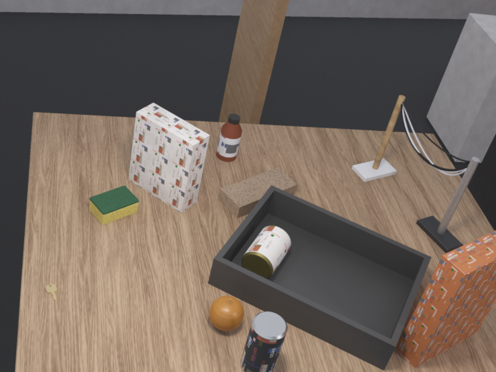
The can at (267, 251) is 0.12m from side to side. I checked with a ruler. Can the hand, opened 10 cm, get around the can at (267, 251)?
nope
